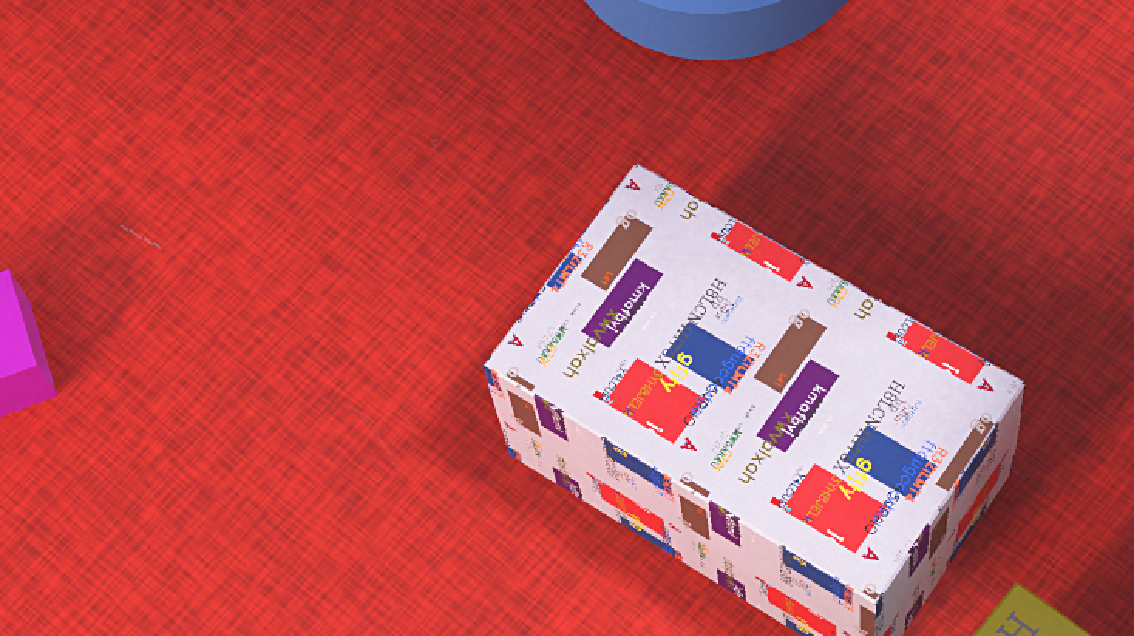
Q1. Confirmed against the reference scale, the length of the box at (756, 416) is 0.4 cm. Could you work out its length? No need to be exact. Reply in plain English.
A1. Roughly 14 cm. The 0.4 cm figure must have the wrong number or unit.

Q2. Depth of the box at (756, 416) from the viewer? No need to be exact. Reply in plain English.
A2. The box at (756, 416) sits about 69 cm away.

